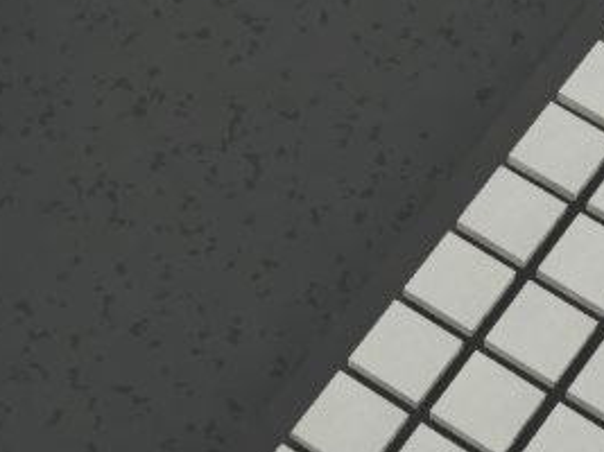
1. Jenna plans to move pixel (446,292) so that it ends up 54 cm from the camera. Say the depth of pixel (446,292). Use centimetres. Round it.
Pixel (446,292) has a depth from the camera of 42 cm.
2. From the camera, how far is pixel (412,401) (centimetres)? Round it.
Along the camera's viewing axis, pixel (412,401) is 41 cm out.
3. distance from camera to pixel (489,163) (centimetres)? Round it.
Relative to the camera, pixel (489,163) sits at a depth of 44 cm.
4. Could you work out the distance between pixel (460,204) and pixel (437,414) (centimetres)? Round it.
The 3D distance between pixel (460,204) and pixel (437,414) comes to 5 cm.
